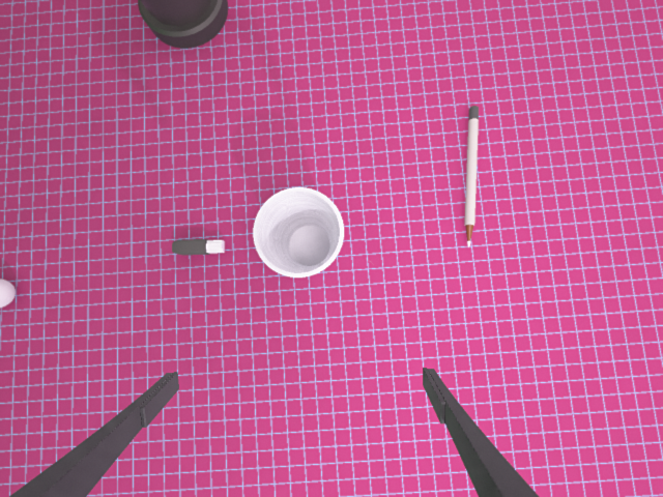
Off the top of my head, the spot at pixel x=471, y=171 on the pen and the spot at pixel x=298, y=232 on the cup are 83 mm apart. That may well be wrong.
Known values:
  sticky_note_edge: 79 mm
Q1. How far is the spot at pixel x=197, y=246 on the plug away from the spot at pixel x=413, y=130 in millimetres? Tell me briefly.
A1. They're about 246 mm apart.

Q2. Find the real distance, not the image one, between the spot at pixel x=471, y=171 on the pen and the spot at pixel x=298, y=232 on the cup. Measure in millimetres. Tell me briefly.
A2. The distance is about 180 mm.

